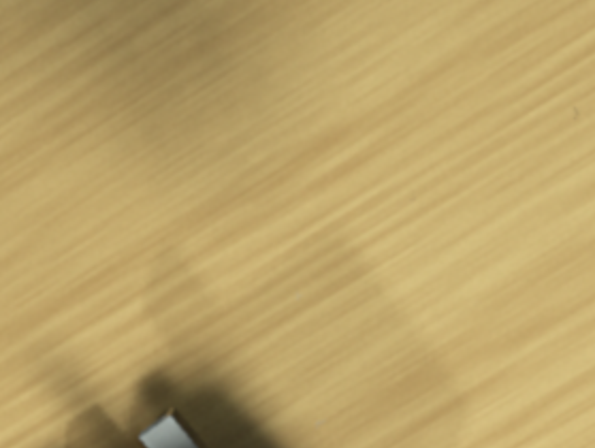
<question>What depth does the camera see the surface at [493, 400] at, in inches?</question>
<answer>7</answer>
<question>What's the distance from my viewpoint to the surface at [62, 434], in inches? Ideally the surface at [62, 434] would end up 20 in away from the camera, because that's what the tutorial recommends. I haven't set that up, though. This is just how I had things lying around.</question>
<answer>7.3</answer>
